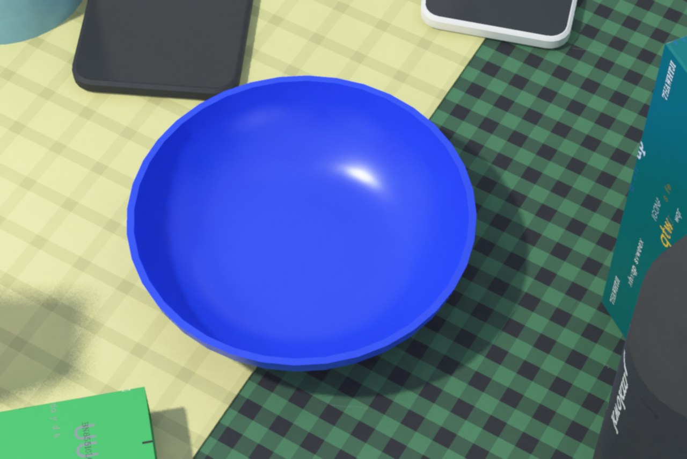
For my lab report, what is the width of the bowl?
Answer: 5.6 inches
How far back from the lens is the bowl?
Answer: 27.6 inches
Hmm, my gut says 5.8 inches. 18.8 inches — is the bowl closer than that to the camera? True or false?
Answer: False
